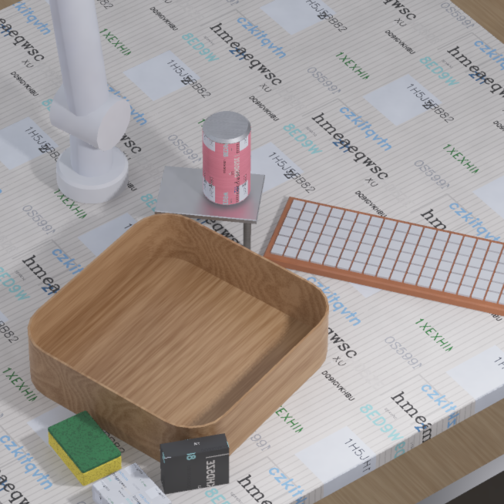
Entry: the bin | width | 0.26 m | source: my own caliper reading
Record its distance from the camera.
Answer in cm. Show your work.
Actual span = 26.0 cm (as stated)
Edges: (73, 278), (285, 400)
Span in pixels = sqrt((285 - 73)^2 + (400 - 278)^2) = 245 px
Focal length: about 3100 px
Distance from the camera = focal length * actual span / span in pixels = 3100 * 26.0 / 245 = 329.0 cm
